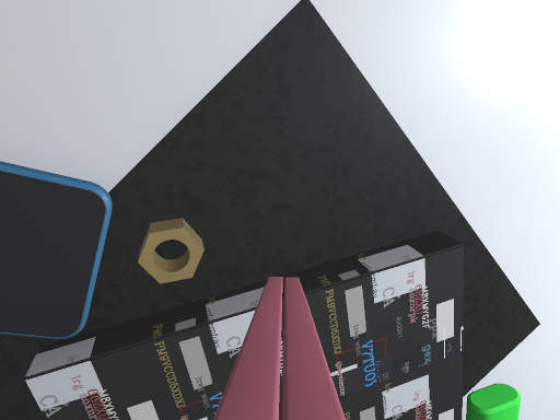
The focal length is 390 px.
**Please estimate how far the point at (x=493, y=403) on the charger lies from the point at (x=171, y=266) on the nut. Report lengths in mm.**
Around 251 millimeters.

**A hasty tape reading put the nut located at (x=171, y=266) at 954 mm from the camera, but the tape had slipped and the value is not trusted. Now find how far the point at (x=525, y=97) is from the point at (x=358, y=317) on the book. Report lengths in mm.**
Around 157 millimeters.

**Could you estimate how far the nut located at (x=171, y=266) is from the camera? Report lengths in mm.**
Around 184 millimeters.

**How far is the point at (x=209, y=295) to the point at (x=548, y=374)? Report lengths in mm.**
Around 287 millimeters.

